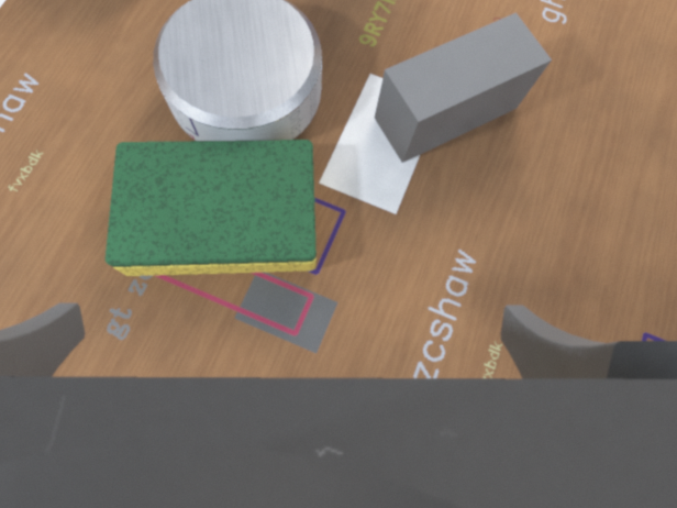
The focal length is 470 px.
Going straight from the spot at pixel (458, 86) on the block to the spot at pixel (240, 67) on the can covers 11cm.
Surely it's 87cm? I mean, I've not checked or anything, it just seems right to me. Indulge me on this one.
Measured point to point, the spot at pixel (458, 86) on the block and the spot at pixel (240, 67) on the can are 11cm apart.
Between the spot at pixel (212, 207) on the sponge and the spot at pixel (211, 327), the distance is 6cm.
